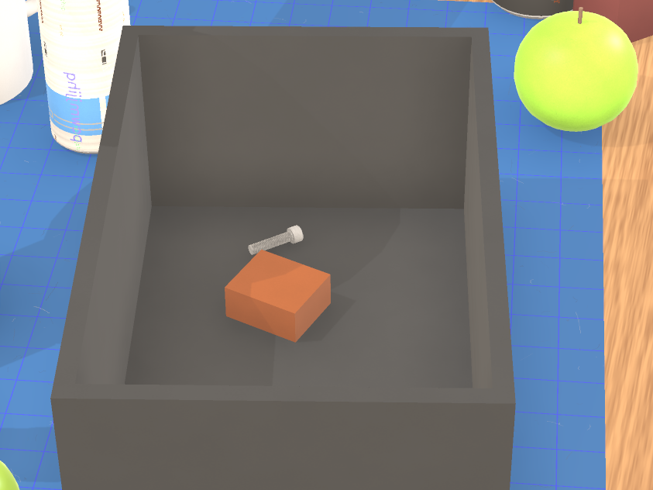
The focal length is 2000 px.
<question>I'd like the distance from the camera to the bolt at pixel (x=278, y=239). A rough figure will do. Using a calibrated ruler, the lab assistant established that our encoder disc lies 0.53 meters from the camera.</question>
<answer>Estimated at 1.12 meters.</answer>
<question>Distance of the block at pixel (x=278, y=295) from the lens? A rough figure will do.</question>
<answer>It's roughly 1.06 meters from the lens.</answer>
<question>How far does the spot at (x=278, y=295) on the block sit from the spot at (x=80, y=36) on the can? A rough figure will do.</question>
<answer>Somewhere around 0.21 meters.</answer>
